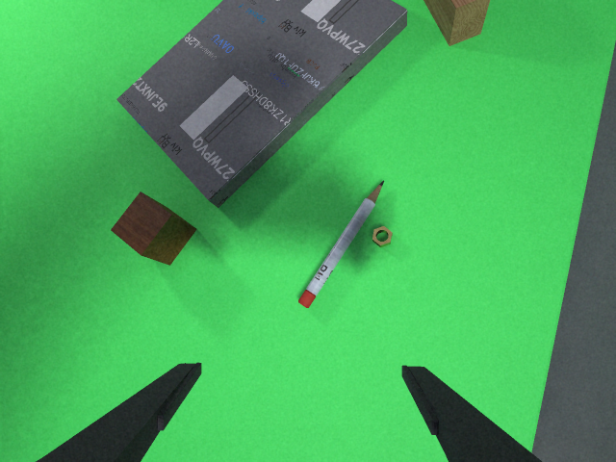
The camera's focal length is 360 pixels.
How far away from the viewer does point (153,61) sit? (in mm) 373 millimeters
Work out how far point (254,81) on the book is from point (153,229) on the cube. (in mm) 153 millimeters
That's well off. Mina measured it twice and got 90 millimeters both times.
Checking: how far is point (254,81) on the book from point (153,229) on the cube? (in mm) 90 millimeters
